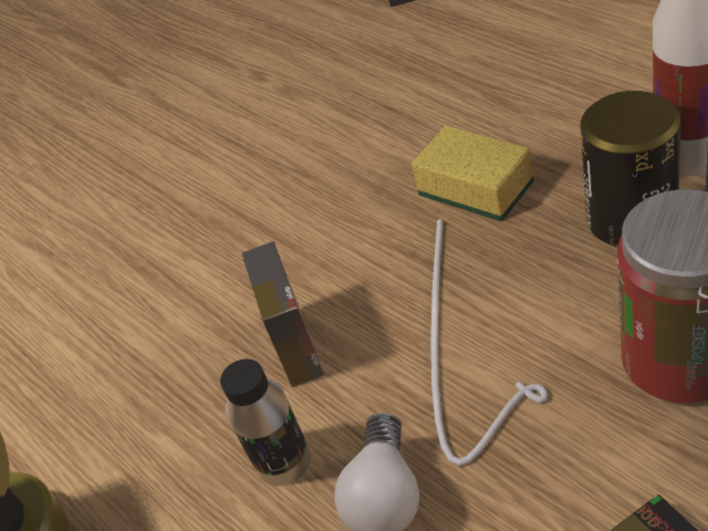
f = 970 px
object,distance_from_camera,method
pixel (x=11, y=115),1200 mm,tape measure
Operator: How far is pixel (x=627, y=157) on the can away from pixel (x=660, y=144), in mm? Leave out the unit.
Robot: 26
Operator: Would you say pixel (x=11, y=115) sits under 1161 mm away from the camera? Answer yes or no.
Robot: no
